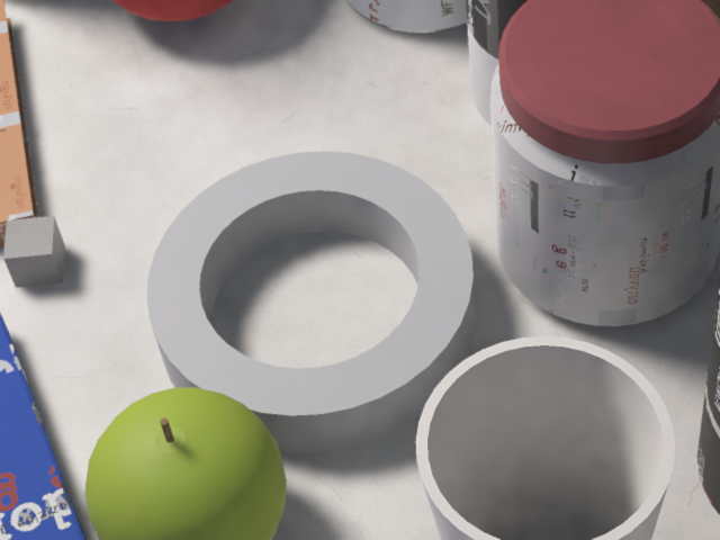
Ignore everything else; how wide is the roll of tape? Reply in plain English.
Looks like 11.1 cm.
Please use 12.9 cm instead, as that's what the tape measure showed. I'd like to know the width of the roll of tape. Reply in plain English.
12.9 cm wide.
